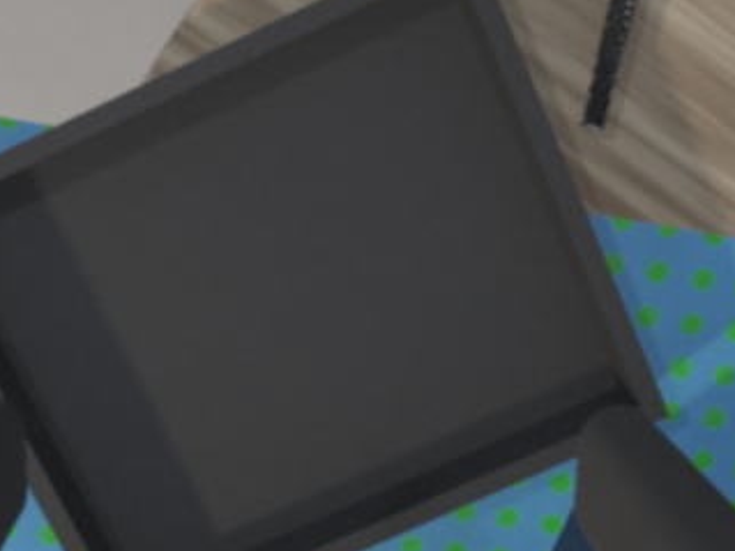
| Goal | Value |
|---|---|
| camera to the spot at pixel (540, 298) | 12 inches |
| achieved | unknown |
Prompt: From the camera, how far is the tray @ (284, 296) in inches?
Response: 11

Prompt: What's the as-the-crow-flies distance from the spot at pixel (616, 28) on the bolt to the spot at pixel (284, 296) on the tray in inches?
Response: 5

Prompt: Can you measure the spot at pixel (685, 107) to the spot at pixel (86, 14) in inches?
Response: 28

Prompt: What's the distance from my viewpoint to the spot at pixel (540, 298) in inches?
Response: 11

